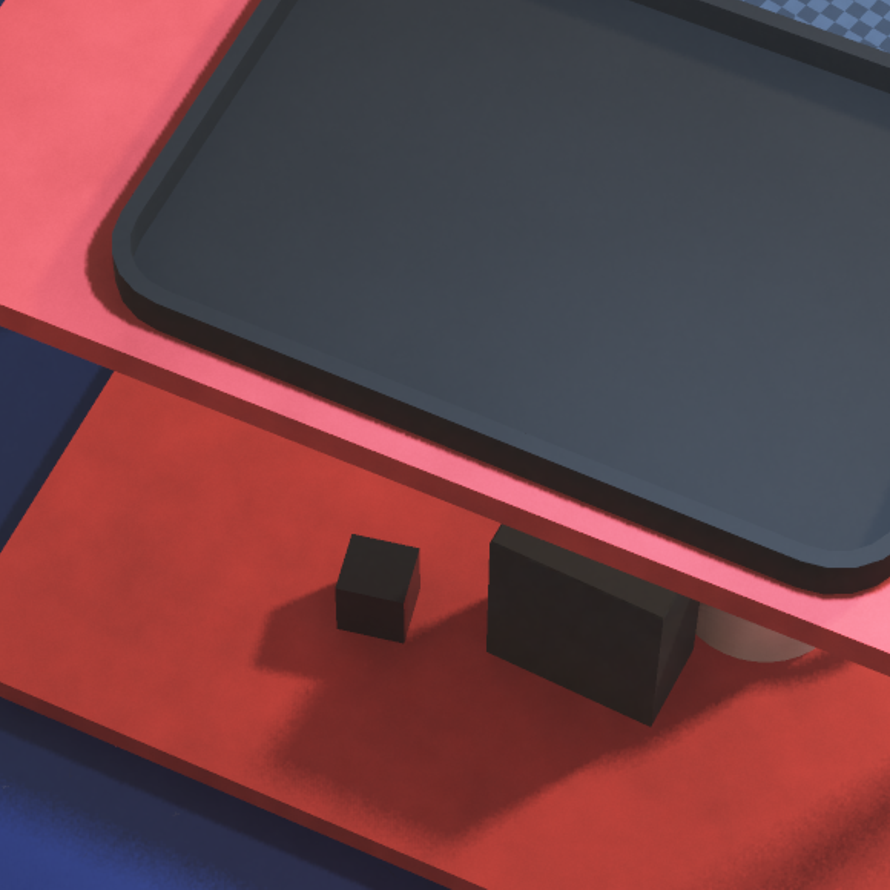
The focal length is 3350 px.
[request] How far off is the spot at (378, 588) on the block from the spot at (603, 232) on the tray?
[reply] 274 millimetres
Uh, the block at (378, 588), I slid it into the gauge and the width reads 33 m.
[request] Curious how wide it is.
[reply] 33 m can't be right. It looks like about 33 millimetres.
